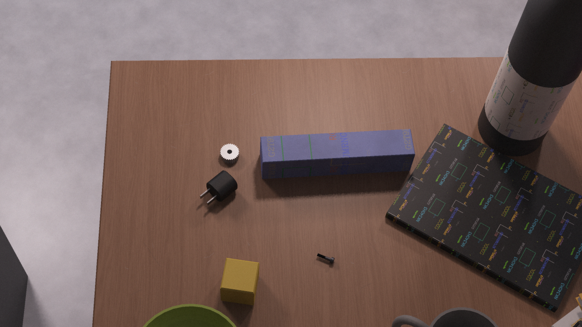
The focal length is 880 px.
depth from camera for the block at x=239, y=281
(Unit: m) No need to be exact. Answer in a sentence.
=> The range from the camera to the block at x=239, y=281 is 1 meter.
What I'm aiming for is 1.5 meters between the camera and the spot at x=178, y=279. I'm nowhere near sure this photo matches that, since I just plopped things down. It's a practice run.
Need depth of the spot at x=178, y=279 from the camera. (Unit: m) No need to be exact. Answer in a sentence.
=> Along the camera's viewing axis, the spot at x=178, y=279 is 1.04 meters out.
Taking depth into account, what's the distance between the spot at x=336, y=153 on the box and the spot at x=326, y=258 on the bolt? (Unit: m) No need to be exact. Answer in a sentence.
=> The distance from the spot at x=336, y=153 on the box to the spot at x=326, y=258 on the bolt is 0.13 meters.
